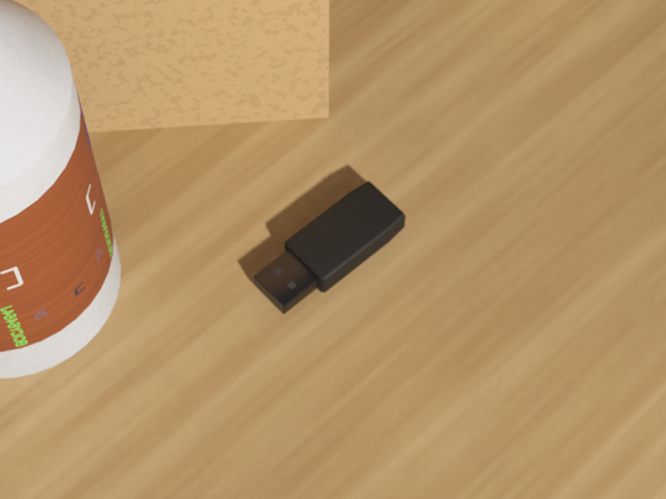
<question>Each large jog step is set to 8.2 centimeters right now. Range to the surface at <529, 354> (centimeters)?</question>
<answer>35.8 centimeters</answer>
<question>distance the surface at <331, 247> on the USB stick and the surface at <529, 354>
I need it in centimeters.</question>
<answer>5.7 centimeters</answer>
